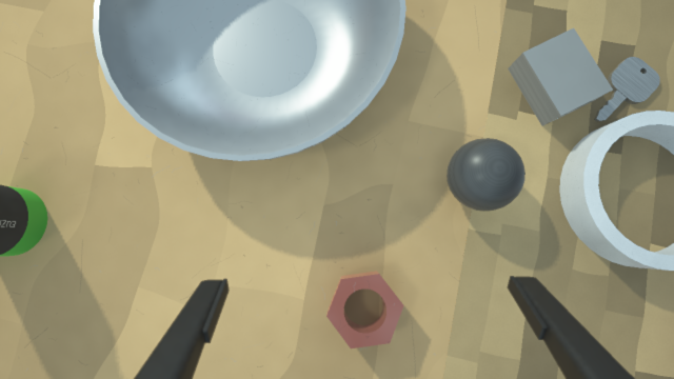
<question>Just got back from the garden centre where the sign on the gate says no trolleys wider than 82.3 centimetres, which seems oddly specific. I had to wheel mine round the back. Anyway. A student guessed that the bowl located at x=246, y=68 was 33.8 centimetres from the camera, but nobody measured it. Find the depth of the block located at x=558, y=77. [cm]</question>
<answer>approximately 22.6 centimetres</answer>
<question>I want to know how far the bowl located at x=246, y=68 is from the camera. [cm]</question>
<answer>approximately 24.9 centimetres</answer>
